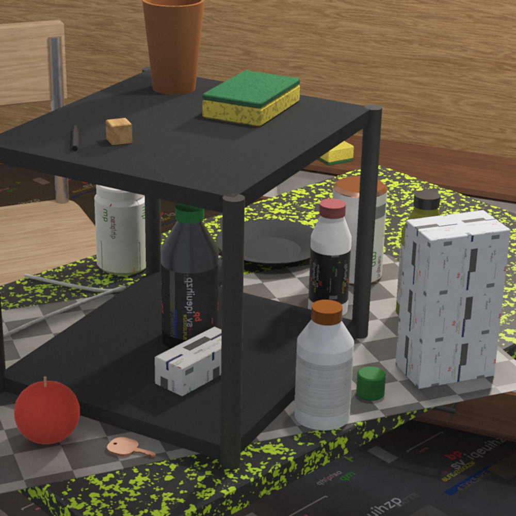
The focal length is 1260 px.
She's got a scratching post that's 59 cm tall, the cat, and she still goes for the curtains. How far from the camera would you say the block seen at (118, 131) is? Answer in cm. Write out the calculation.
True span ≈ 2.4 cm
Edge pixels: (106, 132), (132, 131)
Span in the image = √((132 − 106)² + (132 − 131)²) = 26 px
Depth = focal length × true span / span in the image = 1260 × 2.4 / 26 = 116.3 cm
